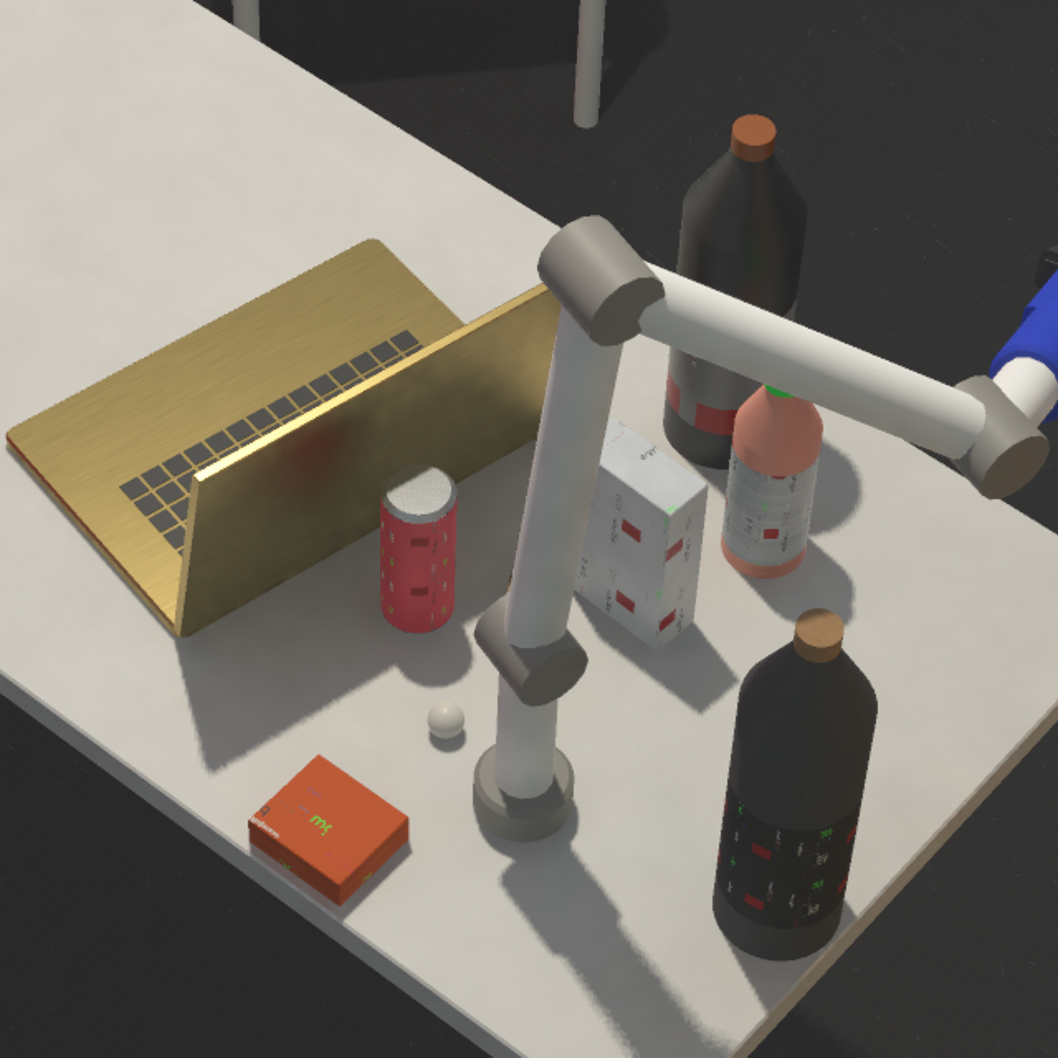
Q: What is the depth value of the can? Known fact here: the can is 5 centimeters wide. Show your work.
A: Actual size: about 5.0 cm, as given
Edges: (381, 548), (455, 548)
Size in pixels = 455 - 381 = 74 px
Focal length: about 3630 px
Distance = focal length * actual size / size in pixels = 3630 * 5.0 / 74 = 245.3 cm
